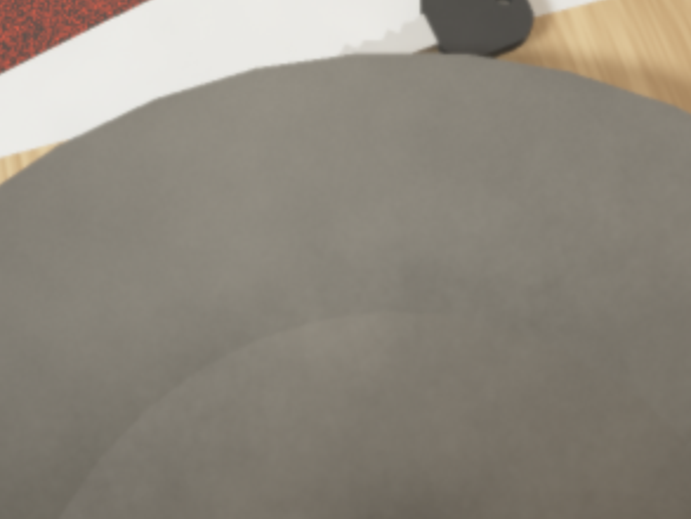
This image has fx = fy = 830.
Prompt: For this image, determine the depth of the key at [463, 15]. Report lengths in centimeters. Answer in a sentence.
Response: The depth of the key at [463, 15] is 19 centimetres.

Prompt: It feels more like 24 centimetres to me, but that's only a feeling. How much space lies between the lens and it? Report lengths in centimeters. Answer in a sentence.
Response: Along the camera's viewing axis, the key at [463, 15] is 19 centimetres out.

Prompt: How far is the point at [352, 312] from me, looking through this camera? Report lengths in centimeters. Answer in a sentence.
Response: The distance from the camera to the point at [352, 312] is 17 centimetres.

